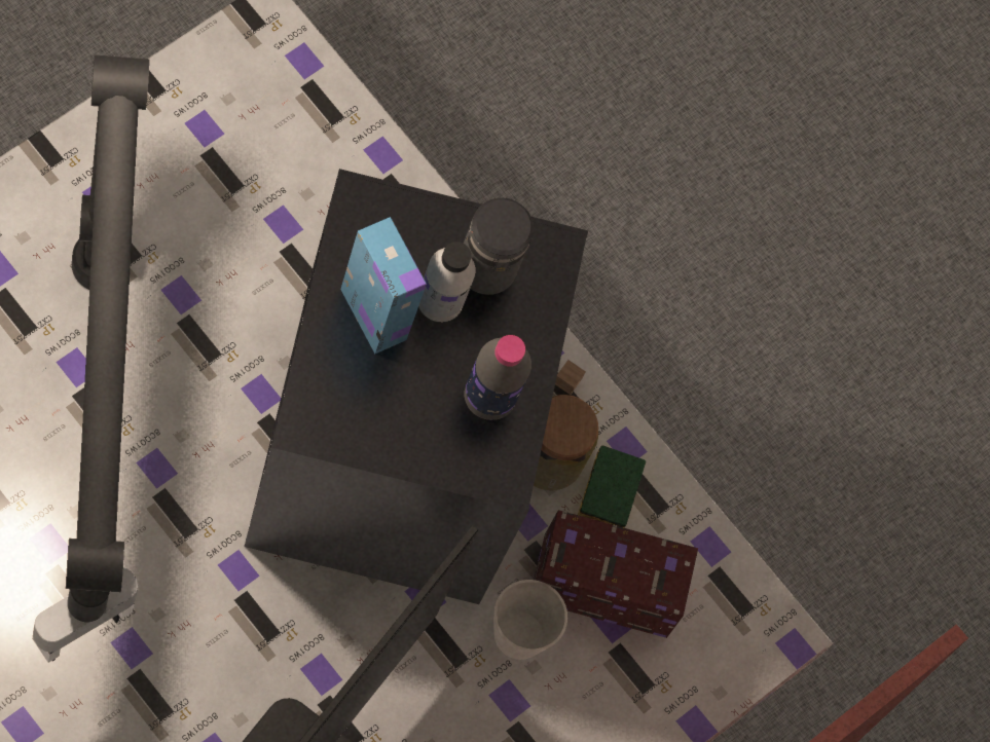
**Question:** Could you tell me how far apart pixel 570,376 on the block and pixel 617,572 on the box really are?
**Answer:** about 0.3 meters

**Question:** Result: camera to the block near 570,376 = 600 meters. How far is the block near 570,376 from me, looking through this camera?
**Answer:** It looks closer to 3.9 meters, so I'd double-check that 600 meters.

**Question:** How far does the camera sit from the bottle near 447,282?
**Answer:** about 3.5 meters

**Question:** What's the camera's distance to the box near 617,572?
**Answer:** about 3.8 meters

